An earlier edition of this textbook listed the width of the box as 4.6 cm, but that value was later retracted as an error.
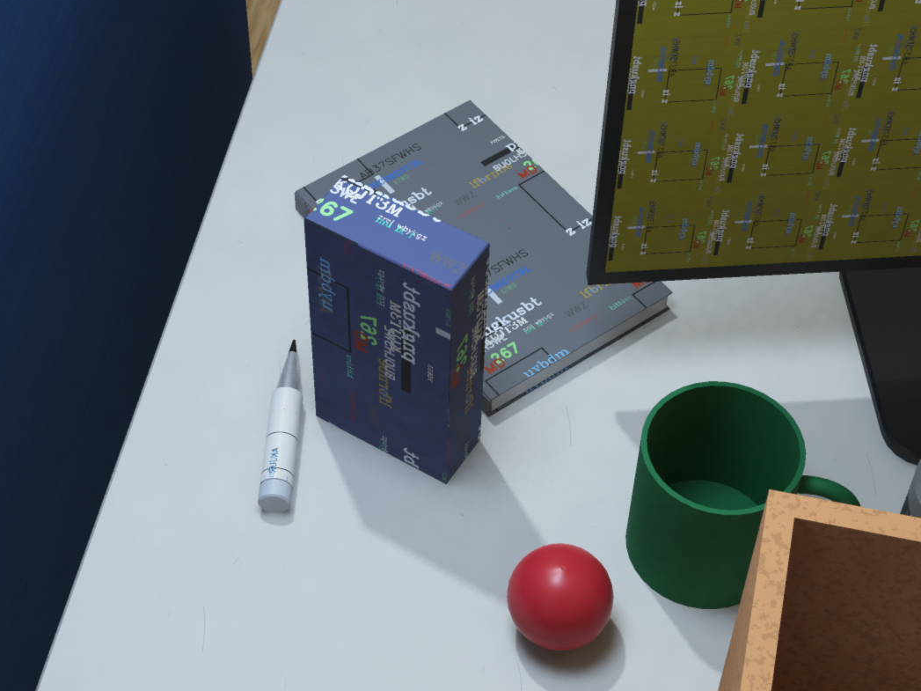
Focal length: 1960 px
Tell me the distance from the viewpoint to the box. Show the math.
Physical span ≈ 9.9 cm
Edges: (311, 325), (485, 334)
Apparent span = √((485 - 311)² + (334 - 325)²) = 174 px
Distance from the camera = focal length × physical span / apparent span = 1960 × 9.9 / 174 = 111.5 cm
